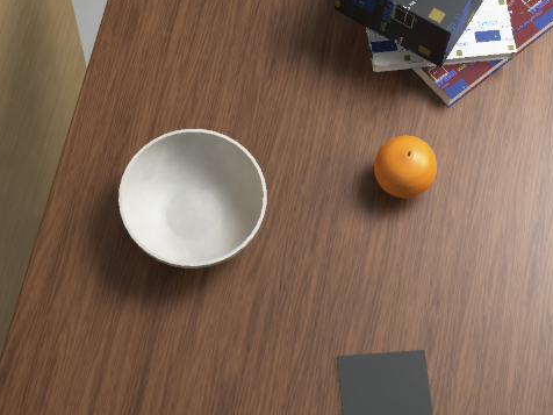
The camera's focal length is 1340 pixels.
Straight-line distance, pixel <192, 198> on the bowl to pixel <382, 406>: 0.3 metres.
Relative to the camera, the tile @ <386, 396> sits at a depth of 1.2 metres.
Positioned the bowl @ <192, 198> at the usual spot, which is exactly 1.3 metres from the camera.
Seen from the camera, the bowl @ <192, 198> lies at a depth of 1.3 metres.
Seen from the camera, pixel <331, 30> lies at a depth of 1.4 metres.
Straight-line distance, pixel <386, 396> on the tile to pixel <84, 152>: 0.4 metres.
